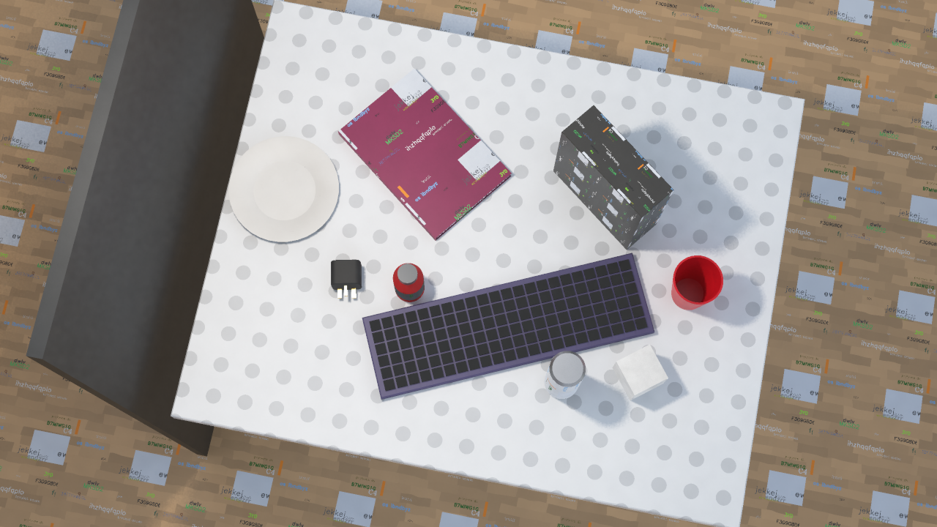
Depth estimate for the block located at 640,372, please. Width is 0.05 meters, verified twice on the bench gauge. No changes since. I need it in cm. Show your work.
Real span ~ 5.0 cm (from the question)
Opposite edges: (620, 382), (659, 362)
Span in pixels = sqrt((659 - 620)**2 + (382 - 362)**2) = 44 px
Focal length ~ 1430 px
Distance from the camera = focal length * real span / span in pixels = 1430 * 5.0 / 44 = 162.5 cm
